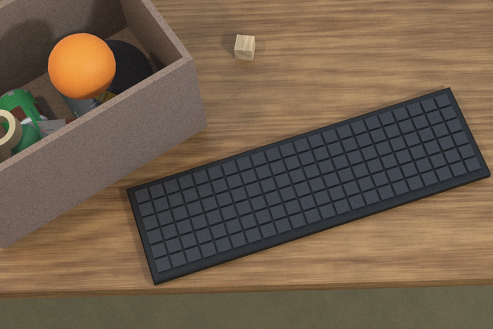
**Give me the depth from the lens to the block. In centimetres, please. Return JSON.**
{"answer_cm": 130}

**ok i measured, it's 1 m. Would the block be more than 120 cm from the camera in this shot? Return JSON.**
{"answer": false}

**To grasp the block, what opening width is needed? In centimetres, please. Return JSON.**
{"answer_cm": 2}

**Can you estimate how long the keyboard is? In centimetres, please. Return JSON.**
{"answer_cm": 33}

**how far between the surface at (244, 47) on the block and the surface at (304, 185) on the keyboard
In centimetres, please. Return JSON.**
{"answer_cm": 16}

